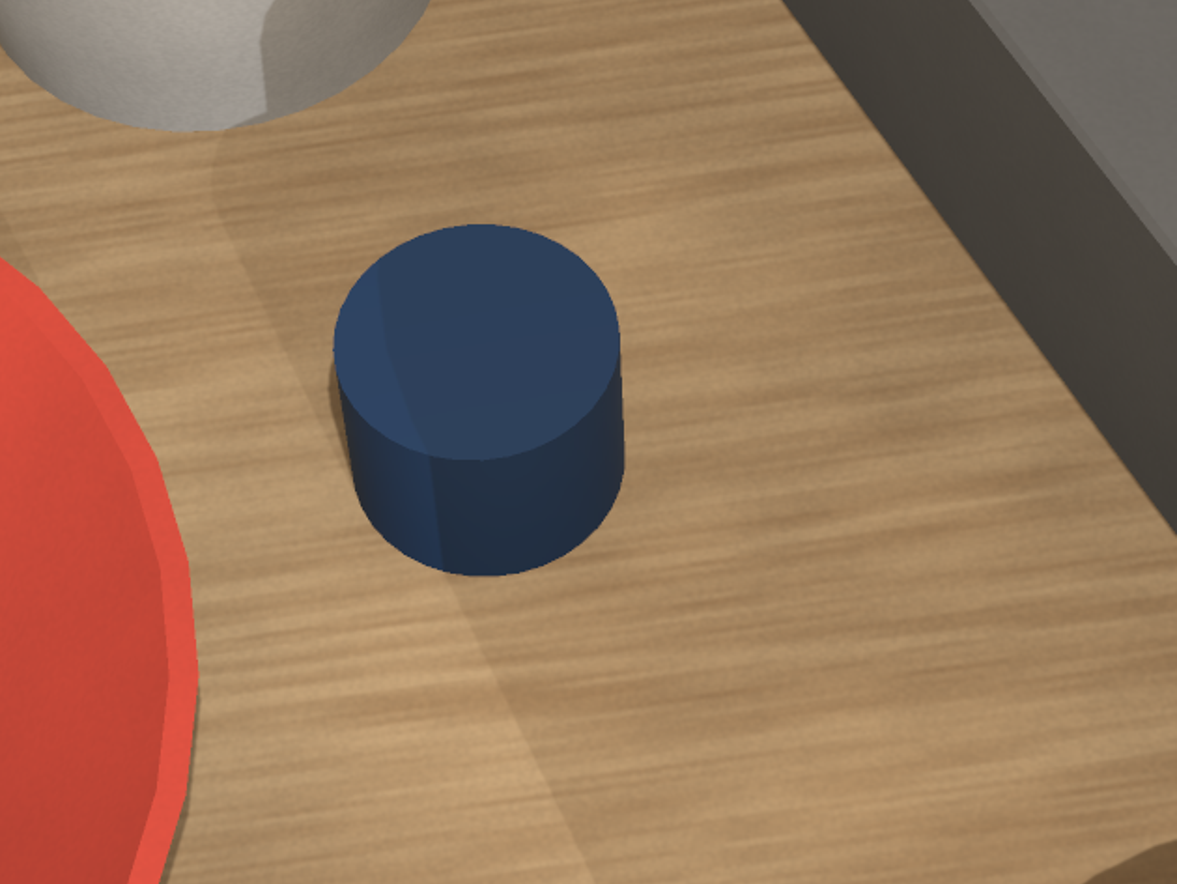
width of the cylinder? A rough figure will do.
0.03 meters

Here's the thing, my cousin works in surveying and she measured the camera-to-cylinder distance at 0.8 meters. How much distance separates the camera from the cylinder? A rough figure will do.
0.8 meters

